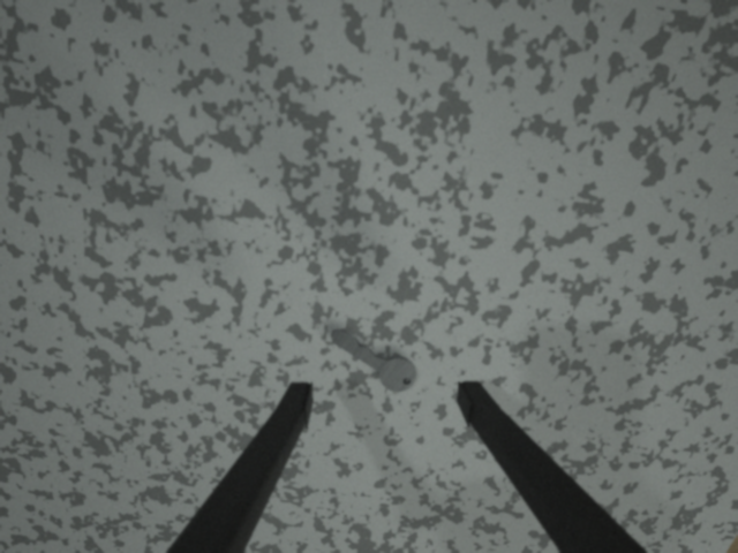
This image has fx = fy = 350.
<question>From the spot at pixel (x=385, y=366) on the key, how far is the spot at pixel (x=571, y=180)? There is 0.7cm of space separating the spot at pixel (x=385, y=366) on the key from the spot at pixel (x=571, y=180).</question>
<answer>I think there's been a mix-up: it looks like 12cm, not 0.7cm.</answer>
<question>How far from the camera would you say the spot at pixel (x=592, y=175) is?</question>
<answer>15.1cm.</answer>
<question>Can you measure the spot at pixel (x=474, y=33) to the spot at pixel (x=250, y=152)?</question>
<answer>10.3cm.</answer>
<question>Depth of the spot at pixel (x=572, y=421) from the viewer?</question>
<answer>18.3cm.</answer>
